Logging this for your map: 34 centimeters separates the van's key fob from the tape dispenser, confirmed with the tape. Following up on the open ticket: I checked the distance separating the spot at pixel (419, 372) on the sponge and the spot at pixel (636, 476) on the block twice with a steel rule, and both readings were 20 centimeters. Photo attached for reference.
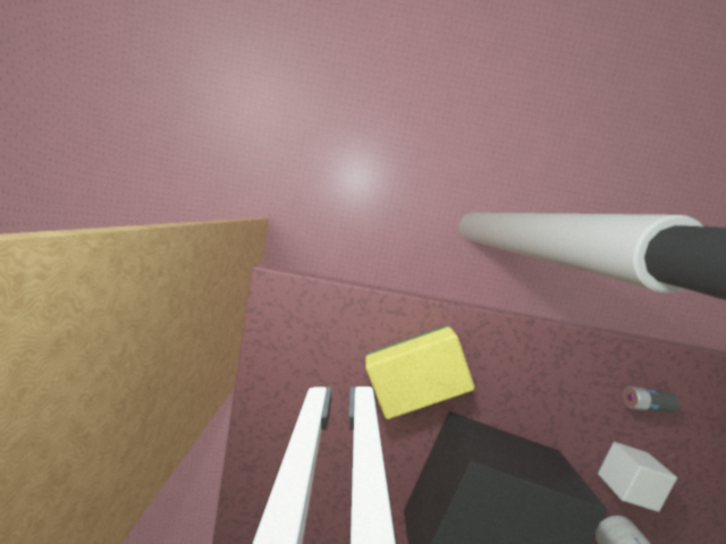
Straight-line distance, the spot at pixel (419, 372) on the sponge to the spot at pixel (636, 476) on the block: 20 centimeters.
